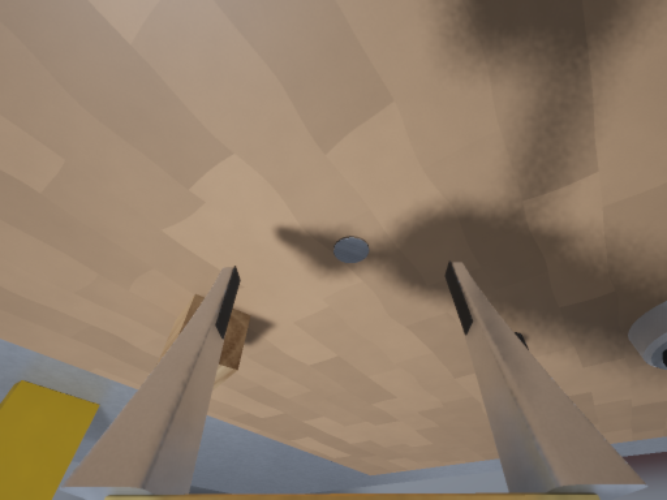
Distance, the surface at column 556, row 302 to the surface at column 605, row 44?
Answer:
16.1 centimetres
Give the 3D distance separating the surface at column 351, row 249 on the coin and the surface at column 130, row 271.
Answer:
13.9 centimetres
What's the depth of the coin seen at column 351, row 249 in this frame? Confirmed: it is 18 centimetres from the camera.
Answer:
18 centimetres
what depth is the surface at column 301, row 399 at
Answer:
34 centimetres
